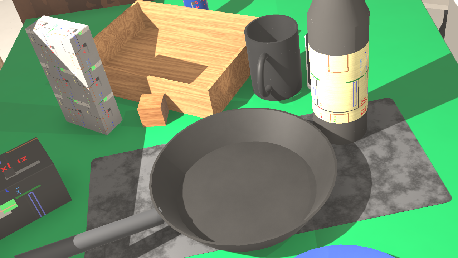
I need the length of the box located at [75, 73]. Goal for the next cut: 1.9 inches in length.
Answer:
7.5 inches
